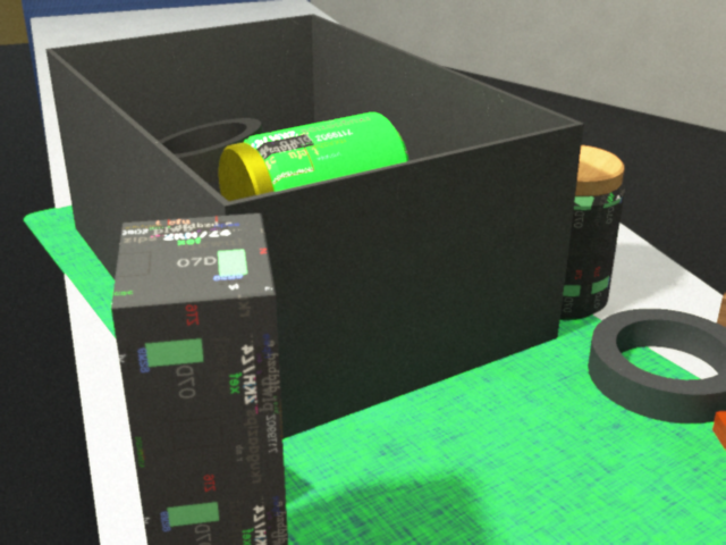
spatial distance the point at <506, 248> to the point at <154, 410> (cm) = 32.3
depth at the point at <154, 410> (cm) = 35.5
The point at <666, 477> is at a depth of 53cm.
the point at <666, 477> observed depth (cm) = 53
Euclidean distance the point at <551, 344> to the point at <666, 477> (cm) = 14.8
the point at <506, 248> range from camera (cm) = 59.4
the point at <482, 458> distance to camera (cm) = 54.5
